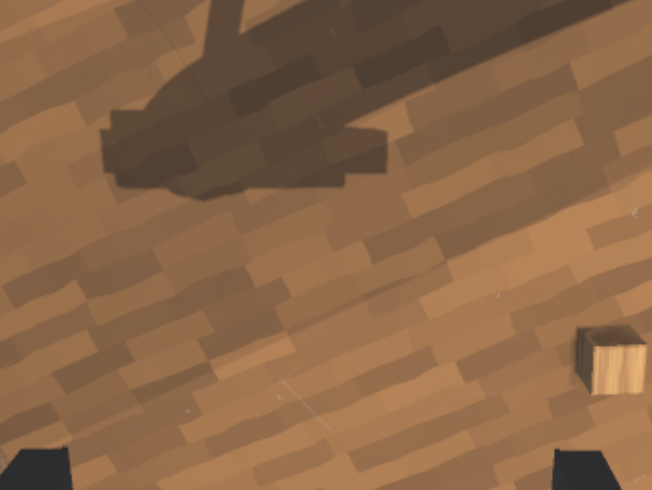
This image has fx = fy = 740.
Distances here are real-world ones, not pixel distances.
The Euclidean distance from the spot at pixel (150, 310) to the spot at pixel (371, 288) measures 13.5 centimetres.
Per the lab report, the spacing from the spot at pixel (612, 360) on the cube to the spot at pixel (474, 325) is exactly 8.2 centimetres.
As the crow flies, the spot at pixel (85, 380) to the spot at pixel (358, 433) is 17.5 centimetres.
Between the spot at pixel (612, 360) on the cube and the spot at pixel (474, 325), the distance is 8.2 centimetres.
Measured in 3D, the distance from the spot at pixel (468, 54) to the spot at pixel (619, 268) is 15.7 centimetres.
